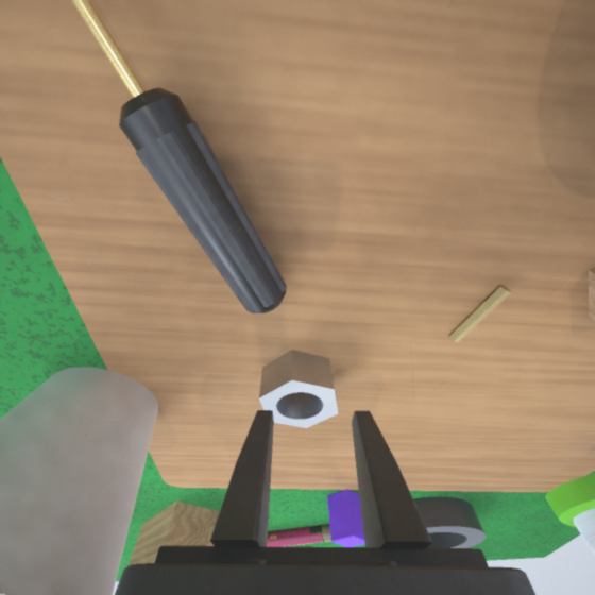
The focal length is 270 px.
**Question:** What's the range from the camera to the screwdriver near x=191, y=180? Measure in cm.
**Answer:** 7.7

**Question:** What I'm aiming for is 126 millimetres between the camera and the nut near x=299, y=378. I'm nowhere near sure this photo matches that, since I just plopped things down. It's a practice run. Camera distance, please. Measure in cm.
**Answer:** 13.1

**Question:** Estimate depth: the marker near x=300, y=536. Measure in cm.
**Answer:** 31.5

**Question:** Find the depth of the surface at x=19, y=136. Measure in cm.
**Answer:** 8.7

